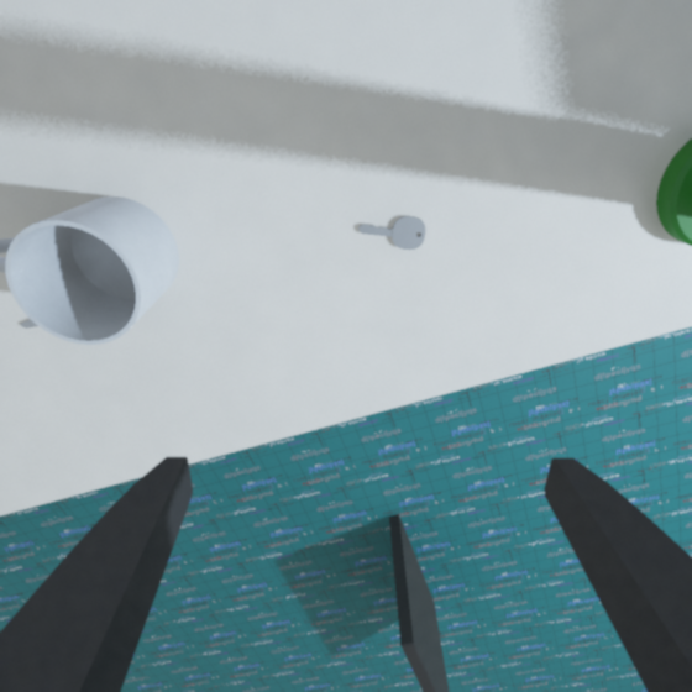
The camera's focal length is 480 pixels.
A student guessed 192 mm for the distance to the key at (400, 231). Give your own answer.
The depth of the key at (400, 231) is 366 mm.
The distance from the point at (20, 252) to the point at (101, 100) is 118 mm.
